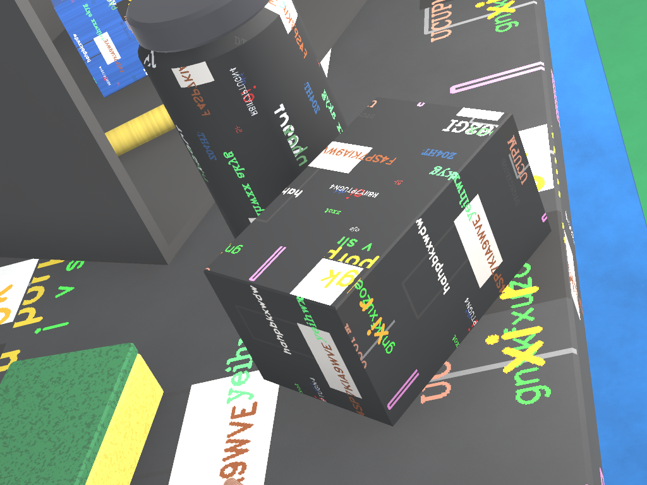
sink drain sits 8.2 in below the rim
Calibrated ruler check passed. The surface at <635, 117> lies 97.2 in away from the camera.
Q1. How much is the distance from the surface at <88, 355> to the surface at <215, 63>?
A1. Straight line: 6.4 in.

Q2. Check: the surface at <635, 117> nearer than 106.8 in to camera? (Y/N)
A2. Y.

